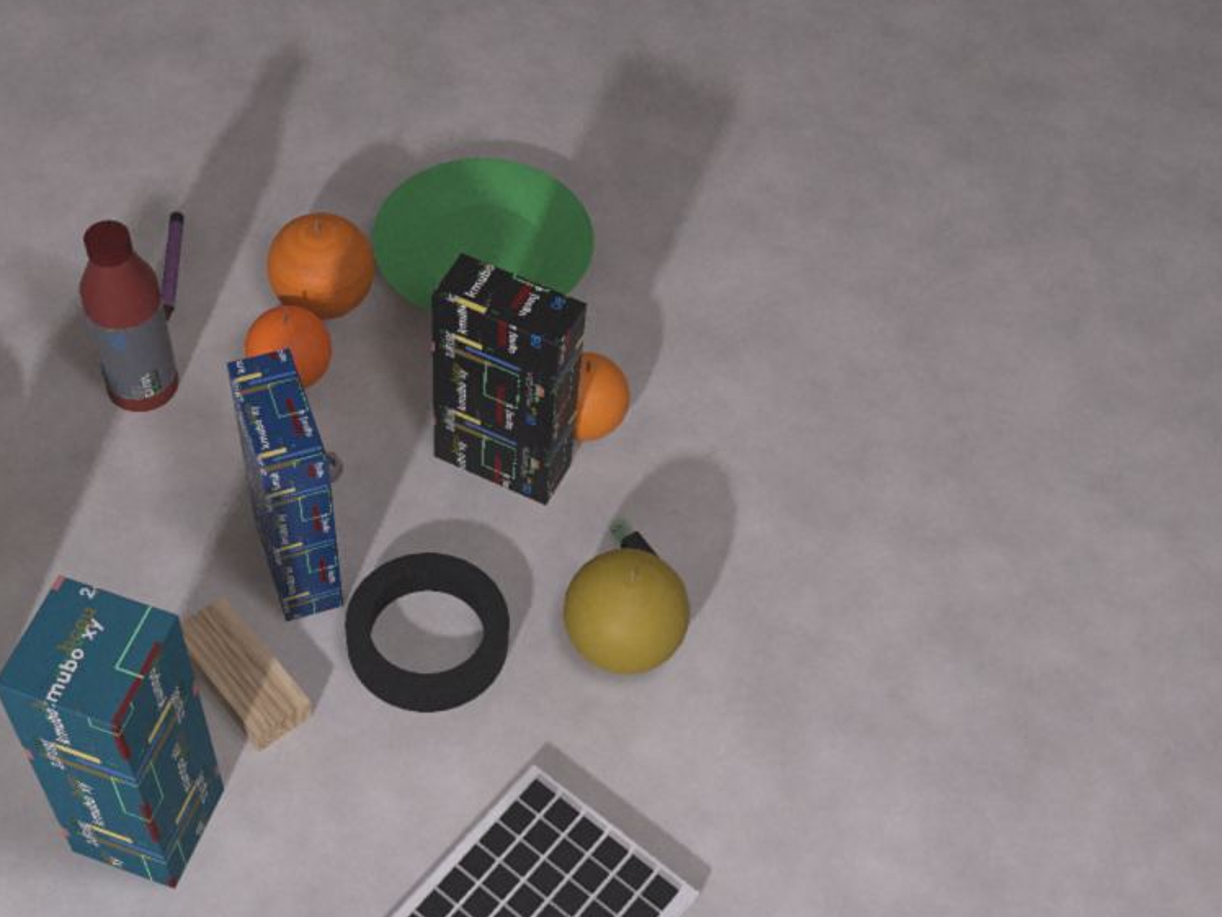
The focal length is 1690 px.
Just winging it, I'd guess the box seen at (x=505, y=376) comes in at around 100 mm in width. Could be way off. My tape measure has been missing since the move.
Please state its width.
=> ~97 mm
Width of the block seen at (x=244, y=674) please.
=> ~44 mm
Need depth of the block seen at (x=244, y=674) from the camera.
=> ~1080 mm
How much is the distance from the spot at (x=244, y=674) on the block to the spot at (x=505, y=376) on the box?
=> ~253 mm
